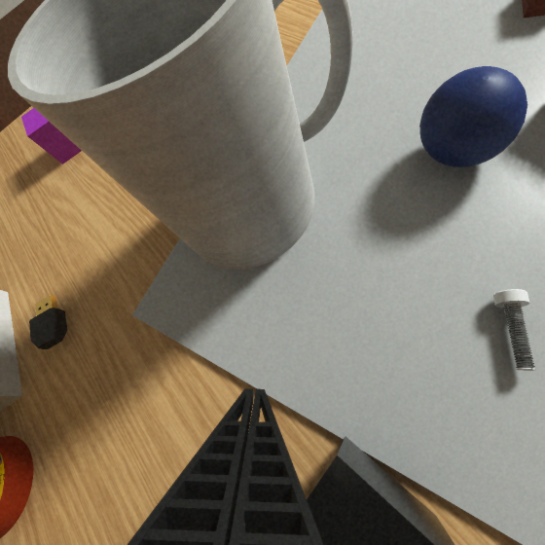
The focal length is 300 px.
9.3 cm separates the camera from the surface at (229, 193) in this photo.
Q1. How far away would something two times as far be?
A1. 18.6 cm

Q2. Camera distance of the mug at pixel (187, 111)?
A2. ~6.8 cm

